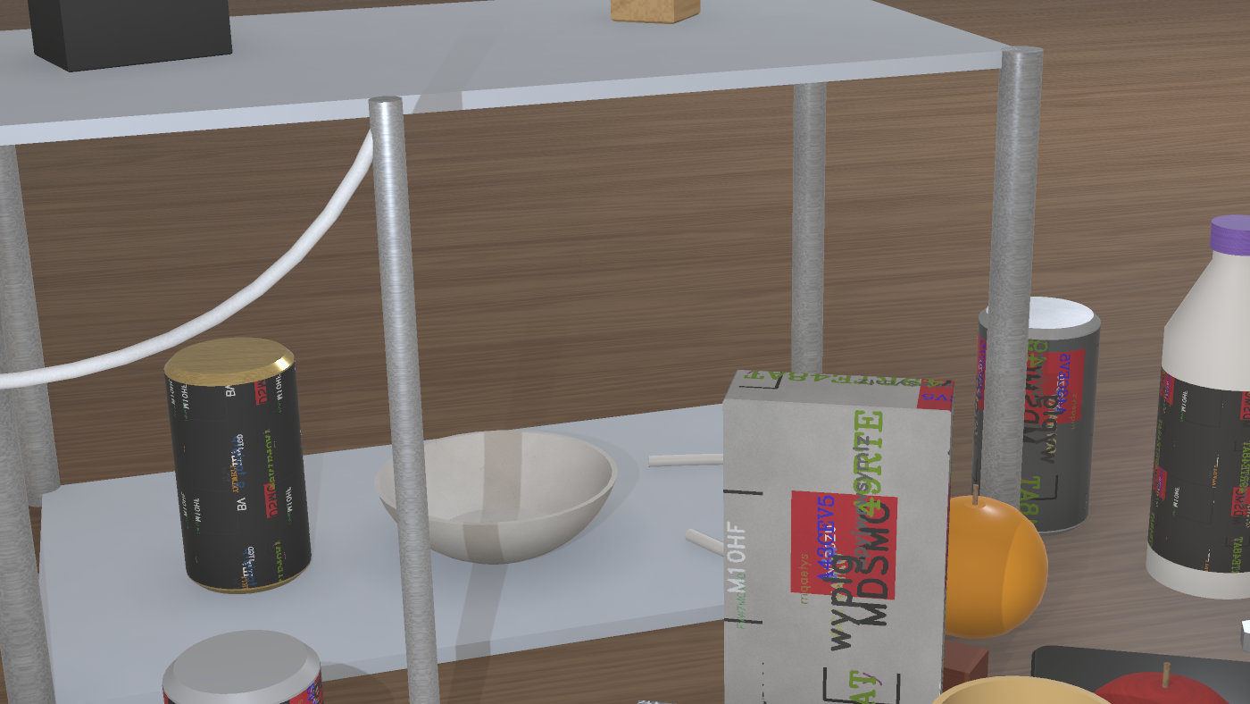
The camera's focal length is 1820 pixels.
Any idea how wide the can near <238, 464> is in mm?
approx. 65 mm
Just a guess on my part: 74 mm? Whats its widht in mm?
approx. 65 mm
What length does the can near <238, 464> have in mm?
approx. 133 mm
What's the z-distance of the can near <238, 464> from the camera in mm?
approx. 922 mm
